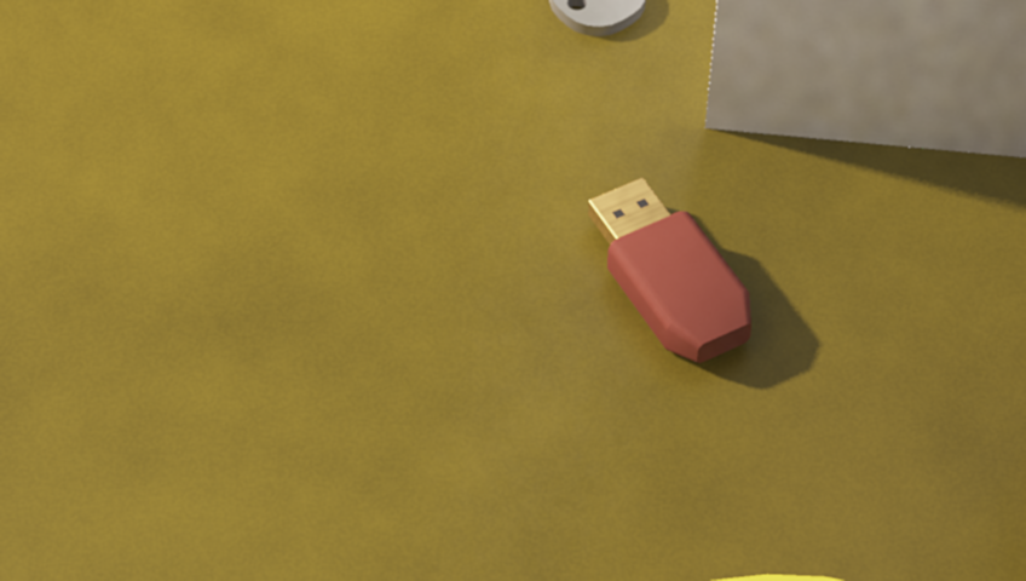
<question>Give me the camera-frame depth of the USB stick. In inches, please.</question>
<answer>Approx. 20.6 inches.</answer>
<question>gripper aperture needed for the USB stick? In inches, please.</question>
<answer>Approx. 0.7 inches.</answer>
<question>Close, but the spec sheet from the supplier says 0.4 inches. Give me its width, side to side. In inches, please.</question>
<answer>0.4 inches.</answer>
